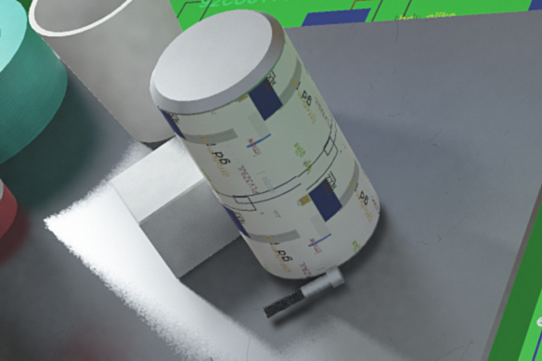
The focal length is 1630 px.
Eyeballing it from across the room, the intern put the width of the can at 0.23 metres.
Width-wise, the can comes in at 0.06 metres.
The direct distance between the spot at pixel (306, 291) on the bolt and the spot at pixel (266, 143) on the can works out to 0.09 metres.
